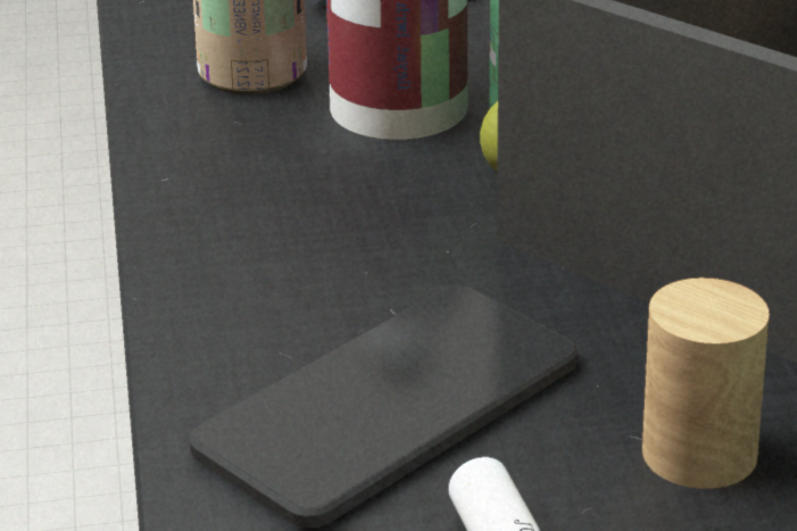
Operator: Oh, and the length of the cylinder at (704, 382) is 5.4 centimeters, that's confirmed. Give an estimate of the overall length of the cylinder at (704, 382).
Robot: 5.4 centimeters
